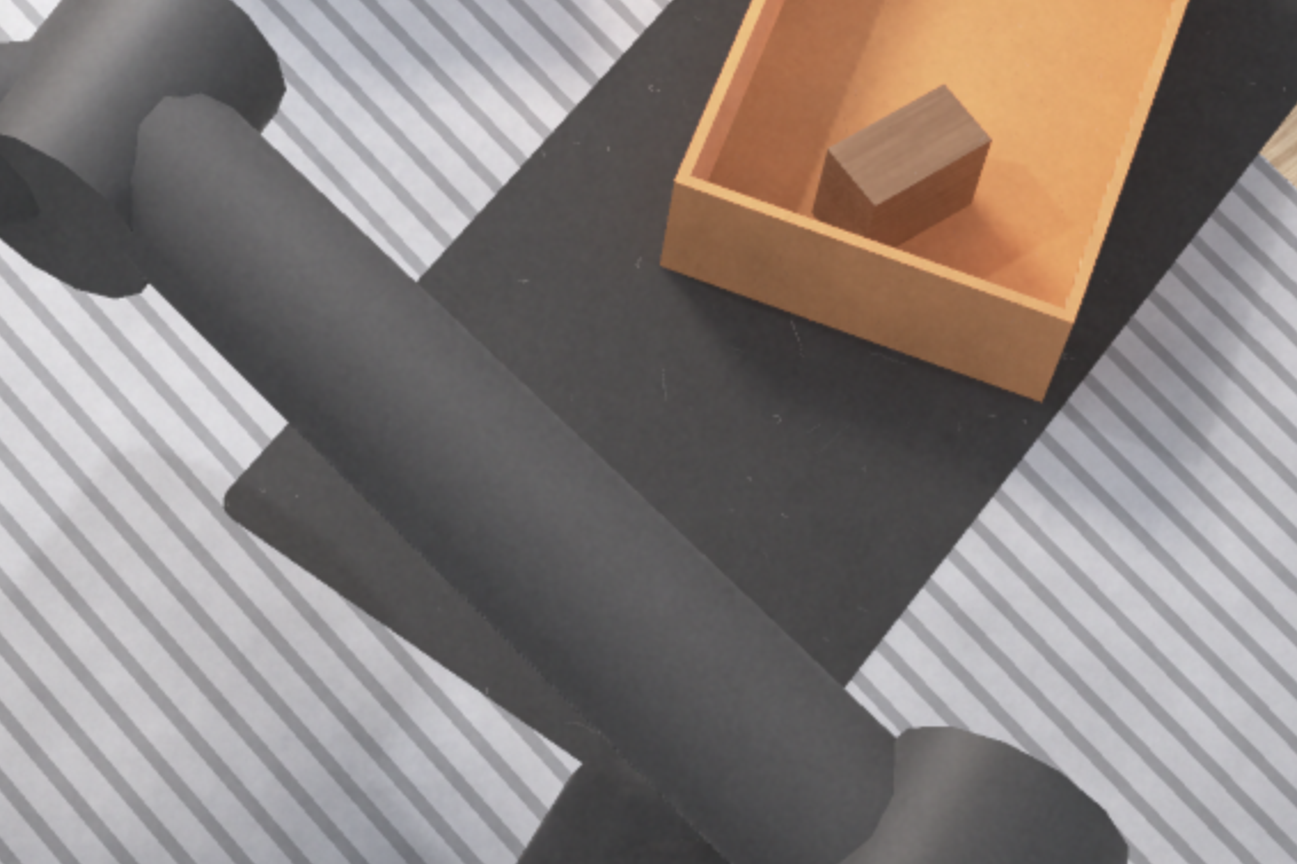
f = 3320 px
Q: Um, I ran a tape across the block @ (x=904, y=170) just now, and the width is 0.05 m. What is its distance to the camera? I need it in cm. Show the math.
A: Actual size = 5.0 cm (given)
Opposite edges: (873, 125), (929, 225)
Apparent size = √((929 − 873)² + (225 − 125)²) = 115 px
Depth = focal length × actual size / apparent size = 3320 × 5.0 / 115 = 144.3 cm
